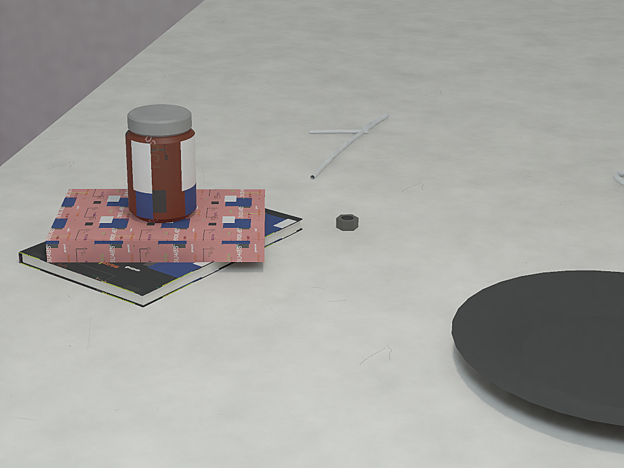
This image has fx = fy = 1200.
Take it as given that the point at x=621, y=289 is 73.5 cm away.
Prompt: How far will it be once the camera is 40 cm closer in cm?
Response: 33.5 cm.

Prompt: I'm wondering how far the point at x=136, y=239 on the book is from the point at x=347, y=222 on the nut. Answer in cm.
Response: Approximately 15.9 cm.

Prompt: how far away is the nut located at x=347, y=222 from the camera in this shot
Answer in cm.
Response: Approximately 84.5 cm.

